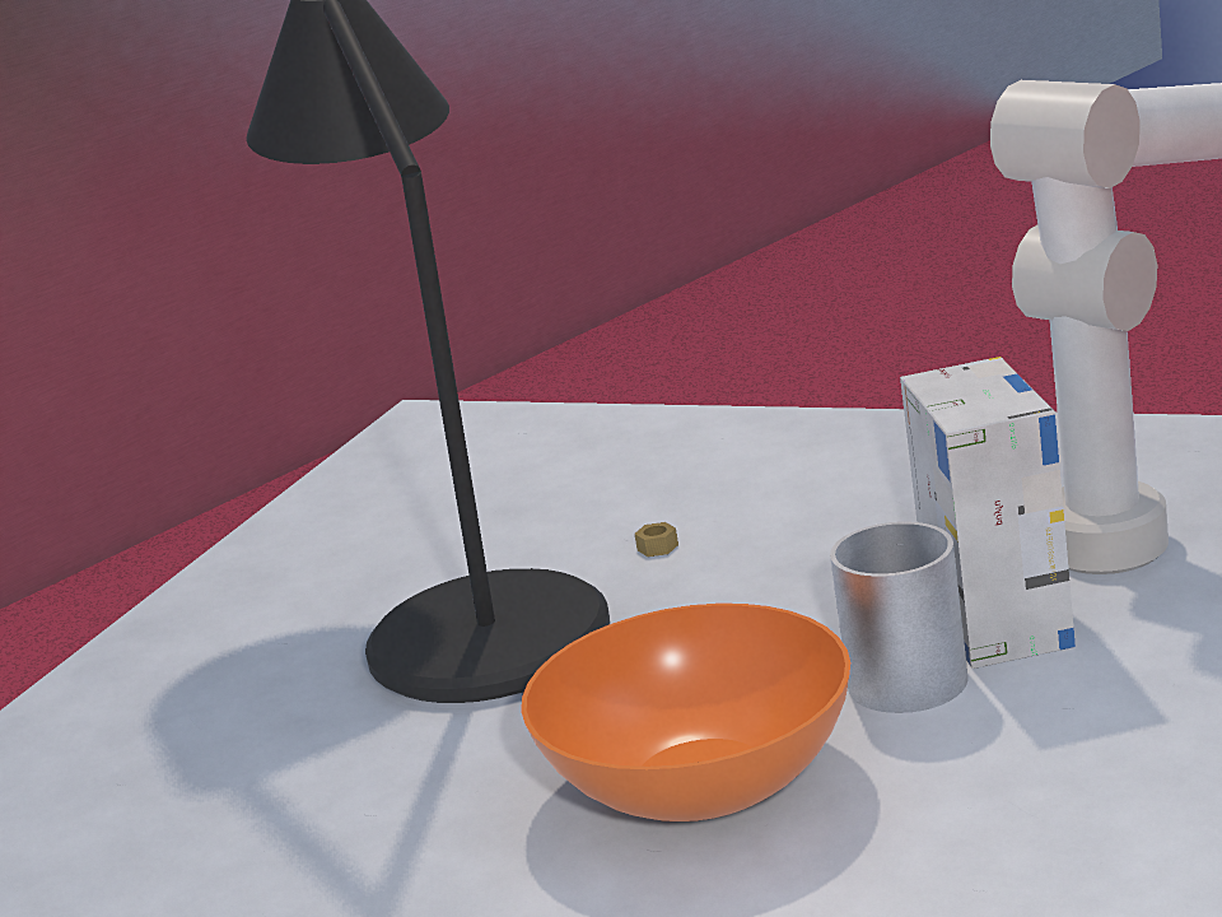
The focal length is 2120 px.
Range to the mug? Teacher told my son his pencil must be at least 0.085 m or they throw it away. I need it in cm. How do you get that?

Actual size ≈ 7.0 cm
Edge pixels: (838, 625), (960, 609)
Size in the image = √((960 - 838)² + (625 - 609)²) = 123 px
Depth = focal length × actual size / size in the image = 2120 × 7.0 / 123 = 120.7 cm
